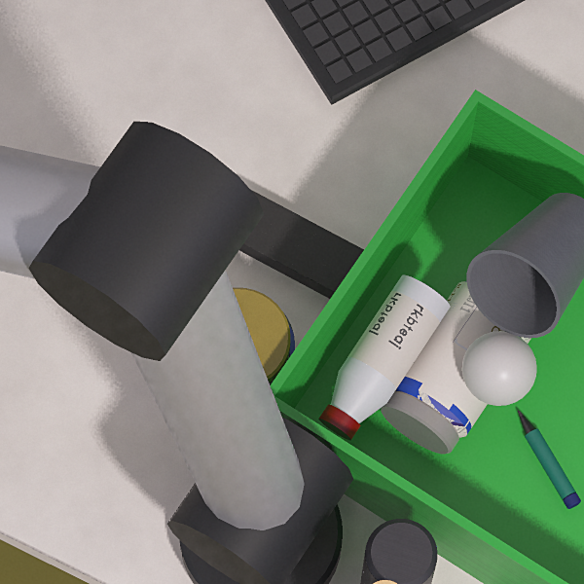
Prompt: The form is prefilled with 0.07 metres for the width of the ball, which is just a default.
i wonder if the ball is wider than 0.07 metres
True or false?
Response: False.

